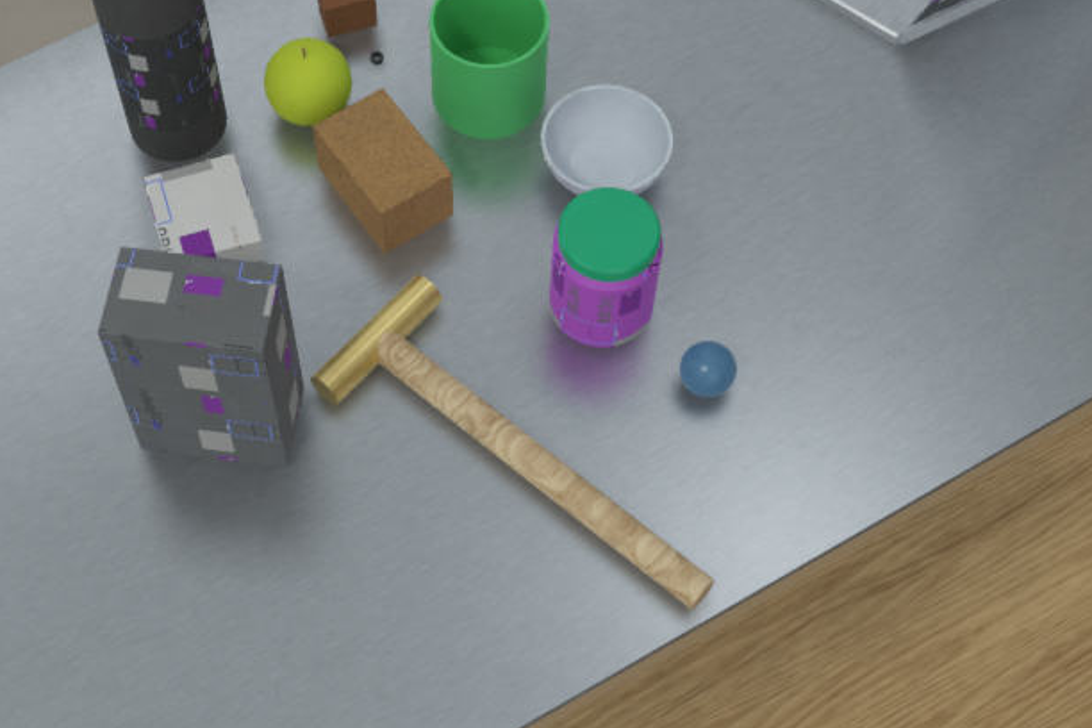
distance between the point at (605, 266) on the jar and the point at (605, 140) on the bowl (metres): 0.2
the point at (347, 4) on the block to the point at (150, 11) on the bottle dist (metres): 0.22
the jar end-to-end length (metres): 0.12
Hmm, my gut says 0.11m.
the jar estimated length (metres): 0.12
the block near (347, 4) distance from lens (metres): 1.43
